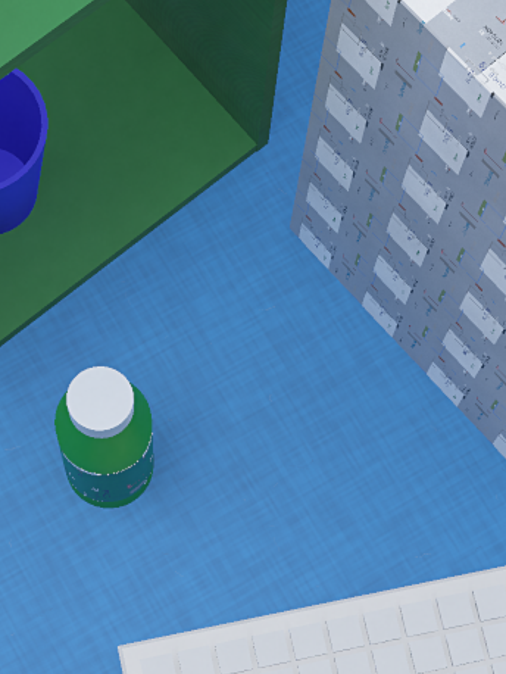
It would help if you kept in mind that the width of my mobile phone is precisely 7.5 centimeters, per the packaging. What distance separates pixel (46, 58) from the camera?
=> Looks like 89.7 centimeters.
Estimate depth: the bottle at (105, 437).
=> The camera is 72.6 centimeters from the bottle at (105, 437).
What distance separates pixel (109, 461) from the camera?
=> 74.2 centimeters.
